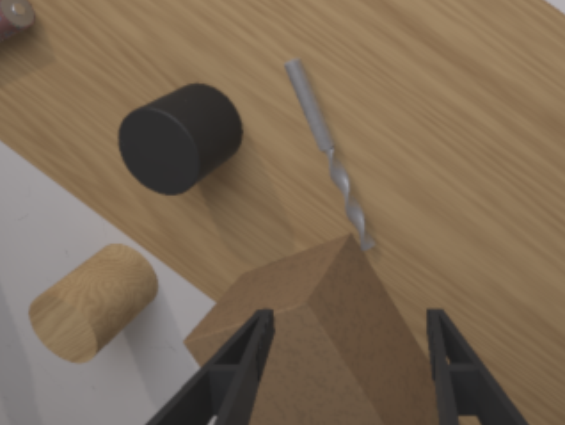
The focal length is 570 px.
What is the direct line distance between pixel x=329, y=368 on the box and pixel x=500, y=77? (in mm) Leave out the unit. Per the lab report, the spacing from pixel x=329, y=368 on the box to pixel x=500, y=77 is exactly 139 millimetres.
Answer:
139
